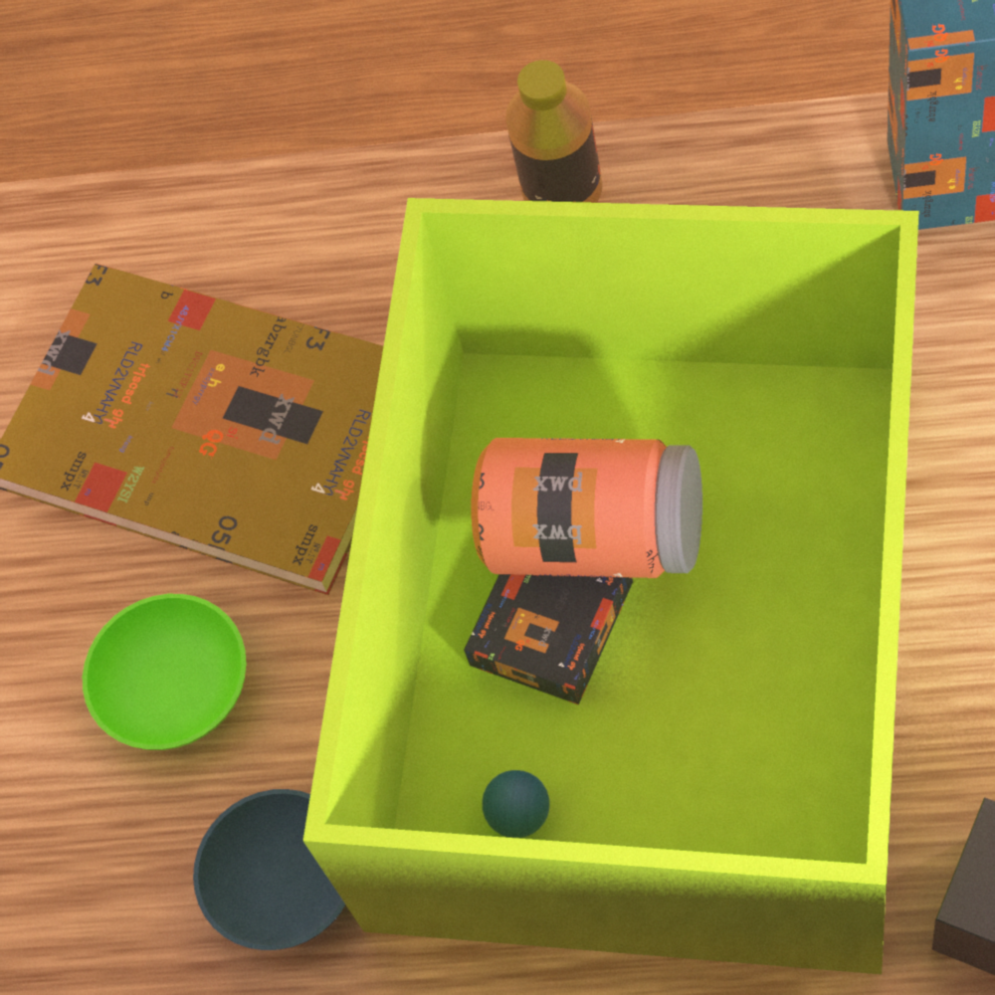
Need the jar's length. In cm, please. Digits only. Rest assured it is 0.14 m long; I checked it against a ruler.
14
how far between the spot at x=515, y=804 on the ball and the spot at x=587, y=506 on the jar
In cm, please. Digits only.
18
